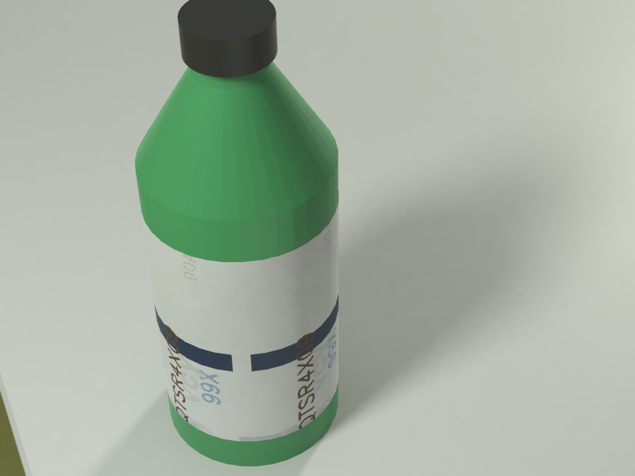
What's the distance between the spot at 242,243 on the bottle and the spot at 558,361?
about 0.175m
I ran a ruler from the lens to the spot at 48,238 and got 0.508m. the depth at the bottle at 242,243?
about 0.346m
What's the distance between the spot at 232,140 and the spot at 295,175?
about 0.022m
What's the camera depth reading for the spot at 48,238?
0.508m
